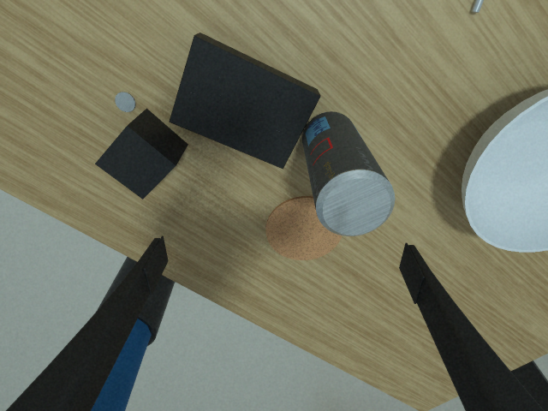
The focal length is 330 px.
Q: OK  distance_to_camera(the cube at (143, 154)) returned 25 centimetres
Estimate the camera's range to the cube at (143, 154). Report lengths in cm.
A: Along the camera's viewing axis, the cube at (143, 154) is 25 cm out.
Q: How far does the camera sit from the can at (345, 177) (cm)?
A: The z-distance from the camera to the can at (345, 177) is 18.2 cm.
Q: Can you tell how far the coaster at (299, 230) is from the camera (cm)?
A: The z-distance from the camera to the coaster at (299, 230) is 33.9 cm.
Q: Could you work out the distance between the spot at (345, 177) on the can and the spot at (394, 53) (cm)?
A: Taking depth into account, the spot at (345, 177) on the can and the spot at (394, 53) are 13.5 cm apart.
